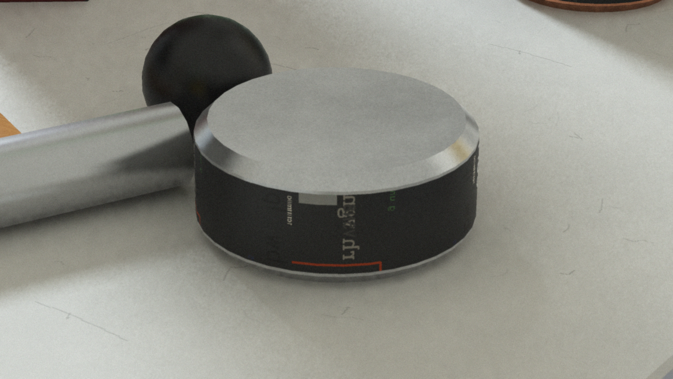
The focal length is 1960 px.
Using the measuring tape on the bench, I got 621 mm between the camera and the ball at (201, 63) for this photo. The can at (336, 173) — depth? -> The camera is 548 mm from the can at (336, 173).
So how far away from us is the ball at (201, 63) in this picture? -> According to the information above, 621 mm.
